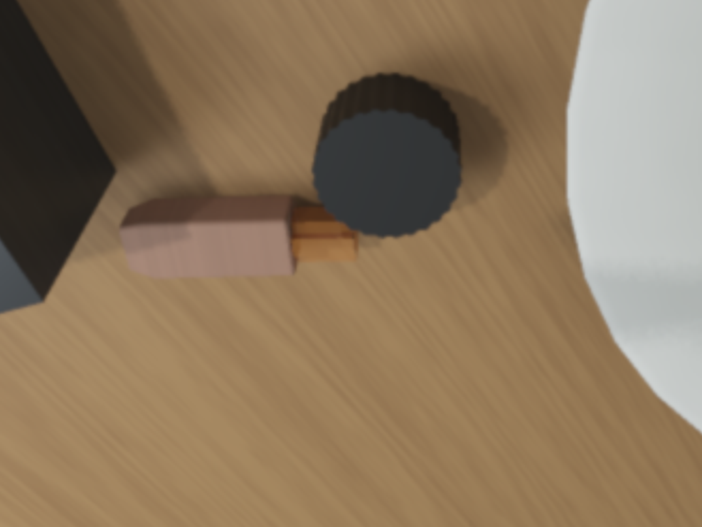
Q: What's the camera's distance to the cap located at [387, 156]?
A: 7.7 in
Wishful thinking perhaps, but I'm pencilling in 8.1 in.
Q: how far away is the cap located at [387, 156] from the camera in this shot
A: 7.7 in
